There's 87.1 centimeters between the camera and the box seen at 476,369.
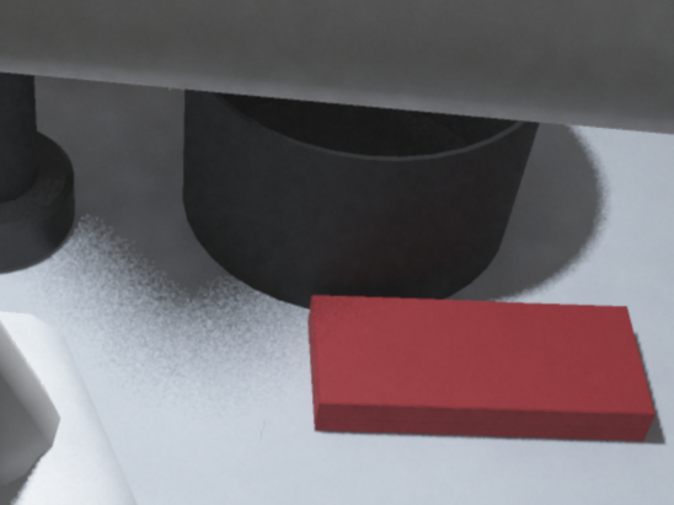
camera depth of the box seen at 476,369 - 87.1 centimeters
